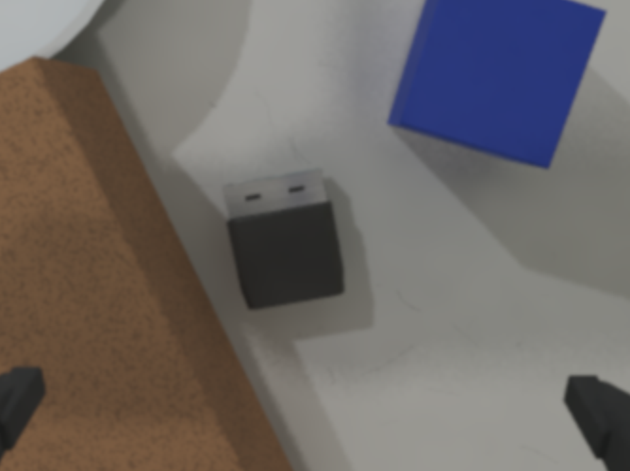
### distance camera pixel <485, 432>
21.7 cm

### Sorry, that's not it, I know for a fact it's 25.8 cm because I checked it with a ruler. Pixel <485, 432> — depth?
25.8 cm

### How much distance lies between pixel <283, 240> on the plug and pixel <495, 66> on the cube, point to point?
8.9 cm

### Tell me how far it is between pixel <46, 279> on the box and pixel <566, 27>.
16.5 cm

